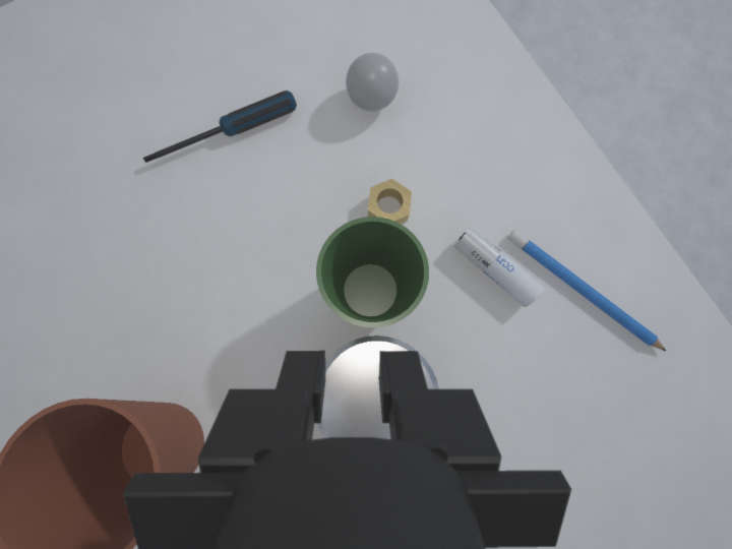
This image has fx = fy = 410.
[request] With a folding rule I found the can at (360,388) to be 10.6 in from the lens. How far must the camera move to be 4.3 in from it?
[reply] 6.3 in
